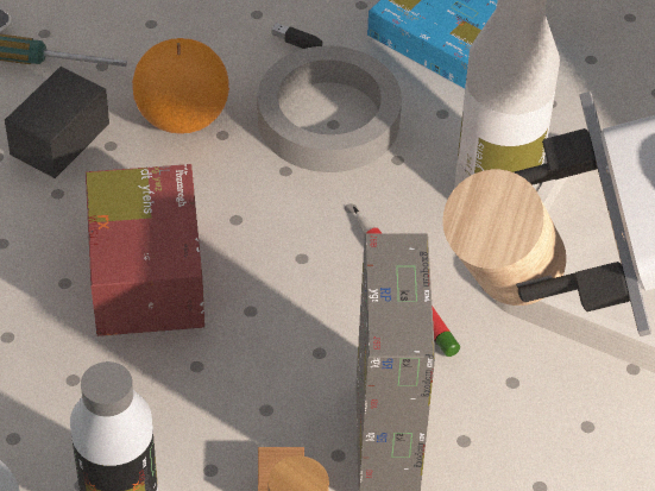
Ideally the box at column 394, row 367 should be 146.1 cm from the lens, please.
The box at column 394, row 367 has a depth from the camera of 108.9 cm.
